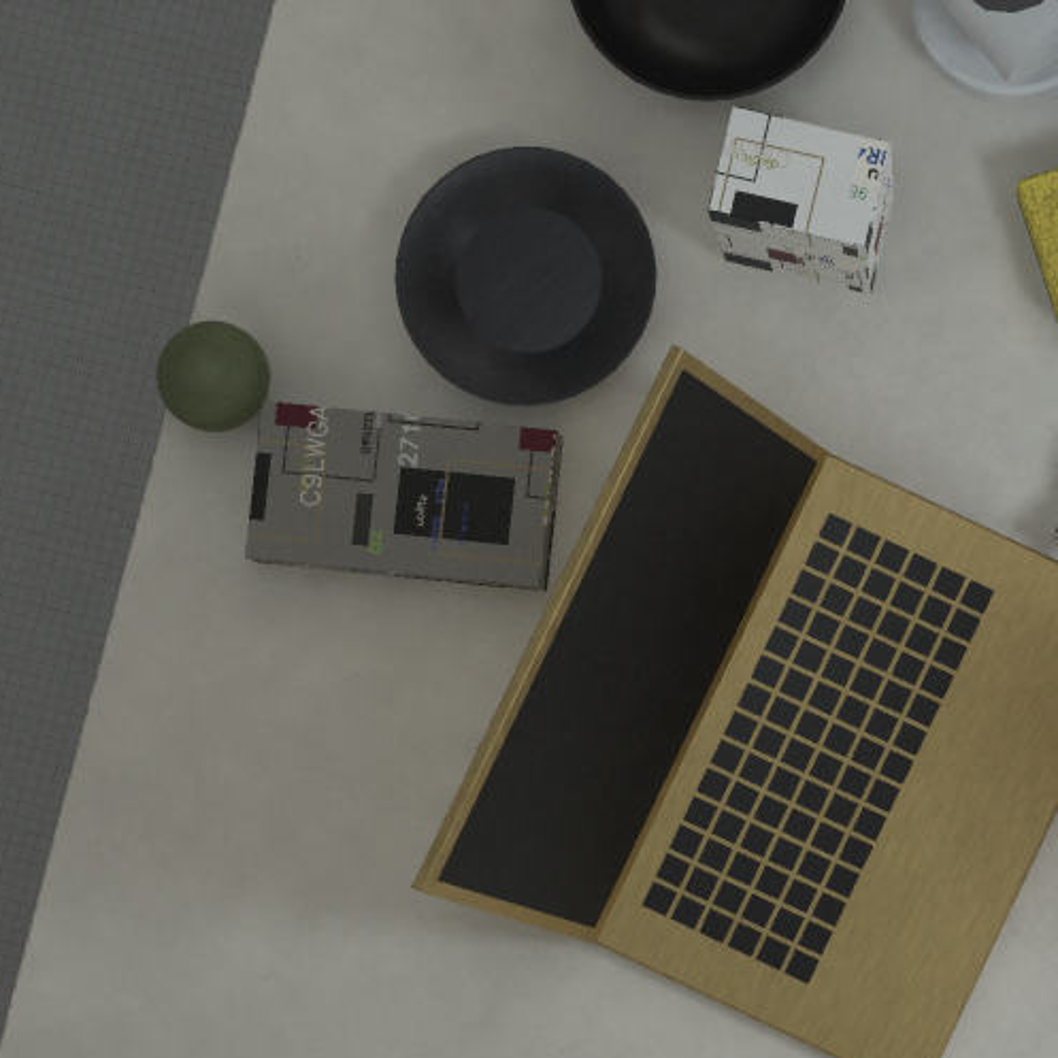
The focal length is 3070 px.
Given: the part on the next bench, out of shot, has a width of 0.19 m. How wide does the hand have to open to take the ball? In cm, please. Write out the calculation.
Distance from the camera ~ 182.3 cm
Opposite edges: (174, 336), (252, 415)
Size in the image = sqrt((252 - 174)**2 + (415 - 336)**2) = 111 px
Actual size = distance from the camera * size in the image / focal length = 182.3 * 111 / 3070 = 6.6 cm
